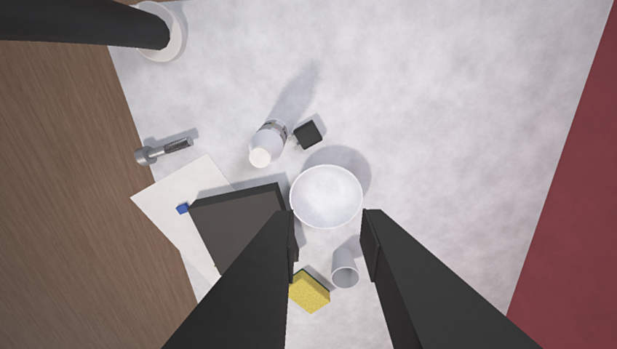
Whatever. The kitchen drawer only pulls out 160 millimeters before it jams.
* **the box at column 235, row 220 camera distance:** 530 millimeters
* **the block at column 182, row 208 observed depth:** 557 millimeters
